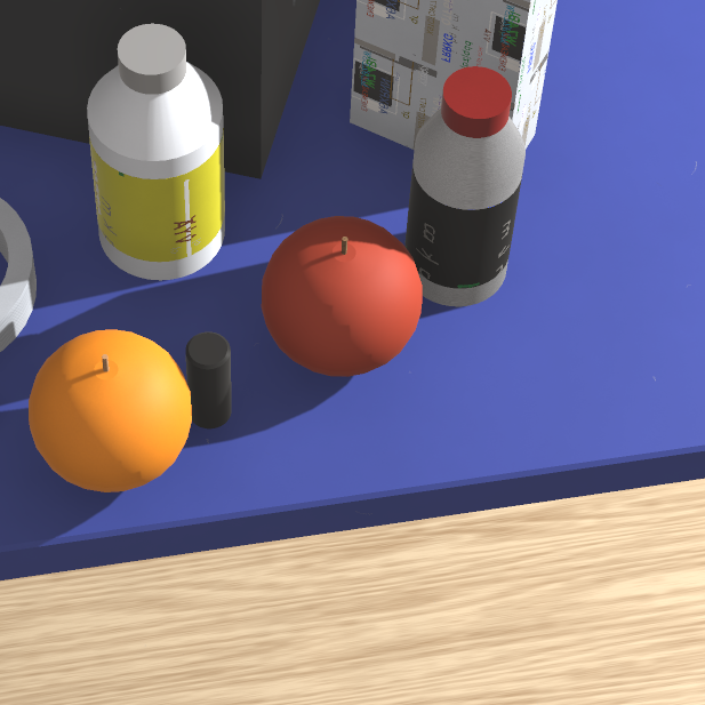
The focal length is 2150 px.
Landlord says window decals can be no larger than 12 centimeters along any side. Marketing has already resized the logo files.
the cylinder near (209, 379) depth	95 centimeters.
